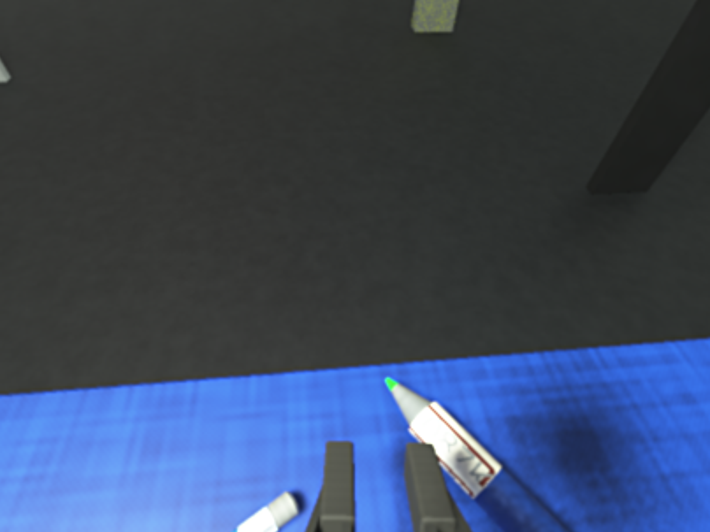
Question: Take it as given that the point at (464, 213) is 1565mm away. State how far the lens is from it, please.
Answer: 1565mm

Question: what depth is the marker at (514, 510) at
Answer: ~134mm

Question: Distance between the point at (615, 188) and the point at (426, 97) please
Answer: ~1059mm

